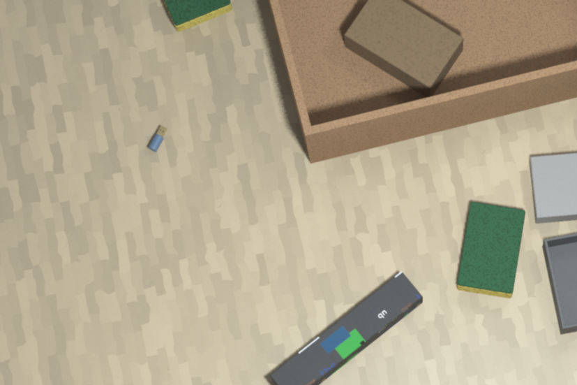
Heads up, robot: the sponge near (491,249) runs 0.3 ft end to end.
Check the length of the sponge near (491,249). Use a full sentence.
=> The longest visible dimension of the sponge near (491,249) is 0.3 ft.
